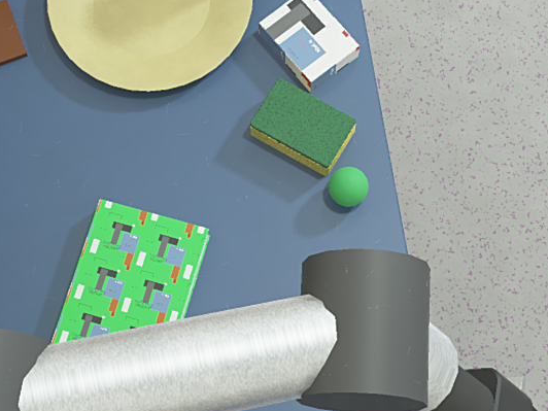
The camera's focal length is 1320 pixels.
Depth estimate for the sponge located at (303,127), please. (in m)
1.43 metres
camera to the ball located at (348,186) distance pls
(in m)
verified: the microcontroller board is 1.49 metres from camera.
1.41 metres
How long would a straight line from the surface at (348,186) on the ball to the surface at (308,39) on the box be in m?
0.18 metres
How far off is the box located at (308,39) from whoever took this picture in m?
1.47 metres
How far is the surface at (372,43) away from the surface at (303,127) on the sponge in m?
1.13 metres
